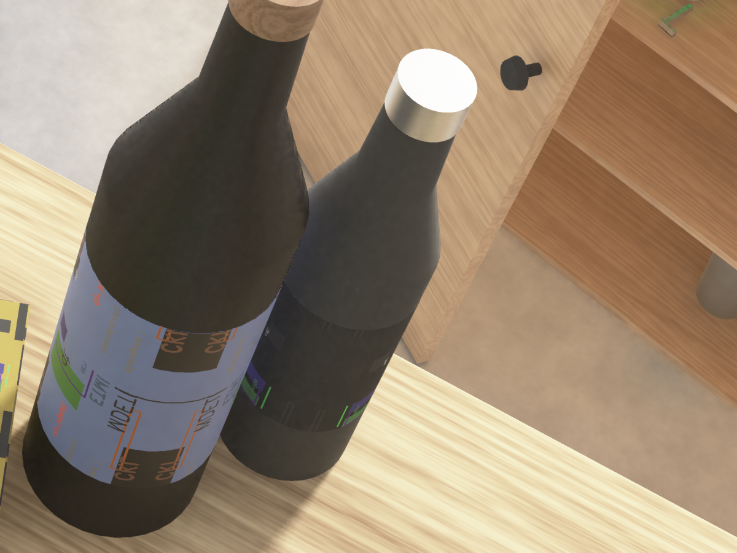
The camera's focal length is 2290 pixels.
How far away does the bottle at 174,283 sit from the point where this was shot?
It's 0.81 meters away.
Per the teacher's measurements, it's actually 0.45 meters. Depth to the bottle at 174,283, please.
The stated value is 0.45 meters.
